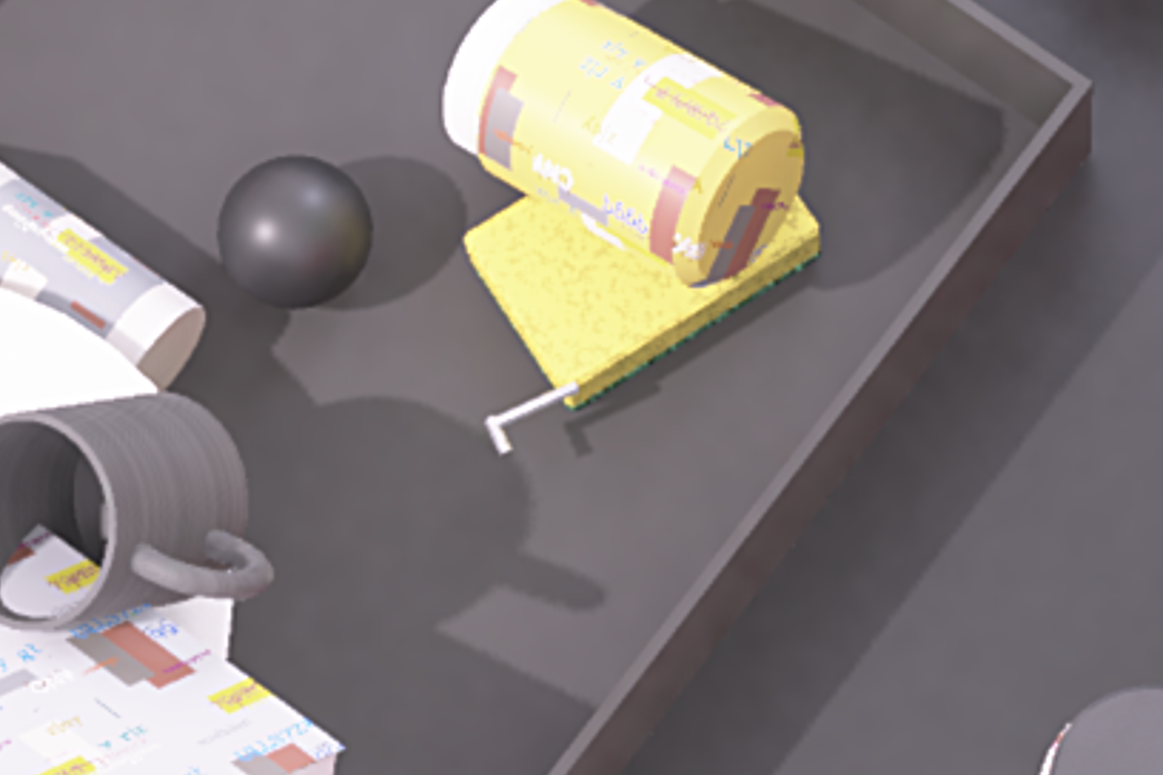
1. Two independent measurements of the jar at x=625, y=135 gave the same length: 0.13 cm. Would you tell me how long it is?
About 0.13 metres, going by the photo. Is 0.13 cm a typo?
